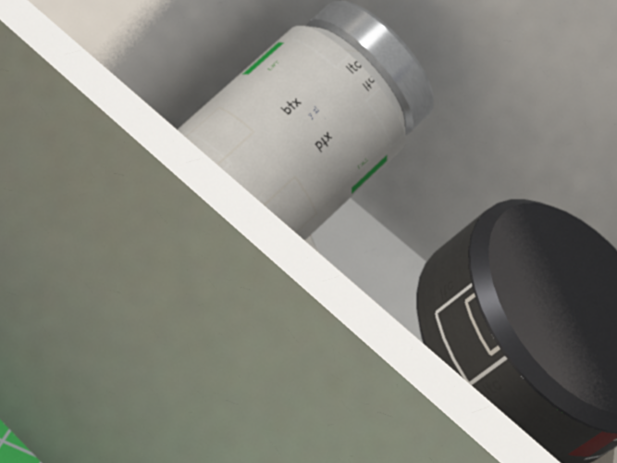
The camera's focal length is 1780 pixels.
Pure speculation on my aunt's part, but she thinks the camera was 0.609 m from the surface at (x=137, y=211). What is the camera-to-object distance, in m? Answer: 0.527 m
